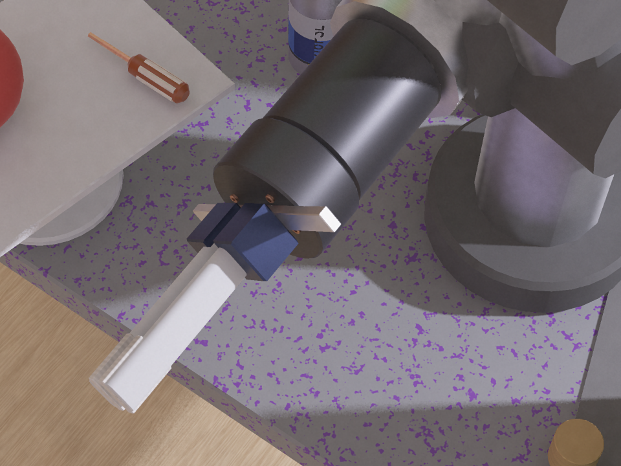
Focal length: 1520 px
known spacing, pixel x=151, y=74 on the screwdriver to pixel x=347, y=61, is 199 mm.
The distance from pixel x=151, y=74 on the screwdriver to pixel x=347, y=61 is 199 mm.
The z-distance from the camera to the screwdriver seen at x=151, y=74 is 919 mm.
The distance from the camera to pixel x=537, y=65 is 773 mm.
